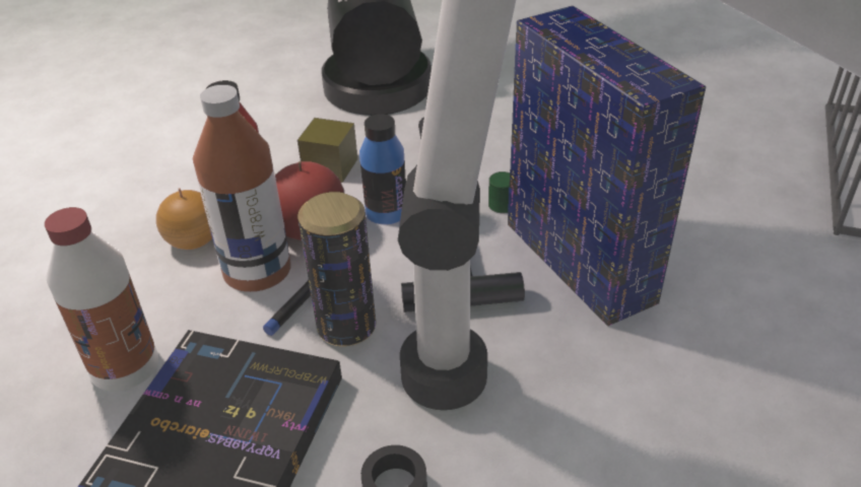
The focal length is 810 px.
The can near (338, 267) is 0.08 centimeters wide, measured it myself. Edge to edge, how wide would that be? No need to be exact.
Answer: 0.08 centimeters can't be right. It looks like about 5 centimeters.
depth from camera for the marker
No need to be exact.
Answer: Approx. 73 centimeters.
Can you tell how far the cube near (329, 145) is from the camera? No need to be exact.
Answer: Approx. 87 centimeters.
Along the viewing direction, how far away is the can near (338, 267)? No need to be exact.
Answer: Approx. 64 centimeters.
